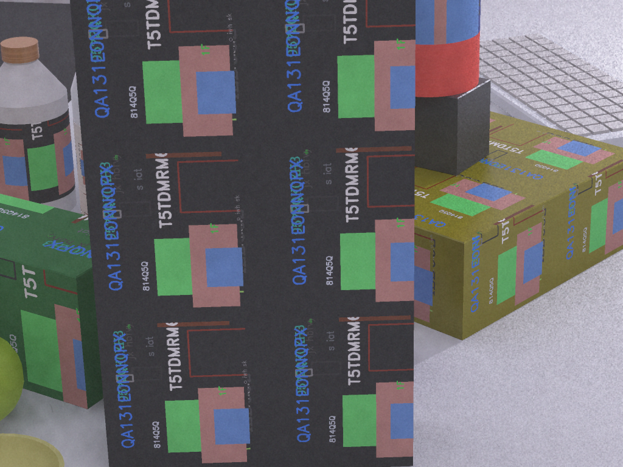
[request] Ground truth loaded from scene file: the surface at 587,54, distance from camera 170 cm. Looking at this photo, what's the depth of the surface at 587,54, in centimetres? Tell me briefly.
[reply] 170 cm, as you mentioned.
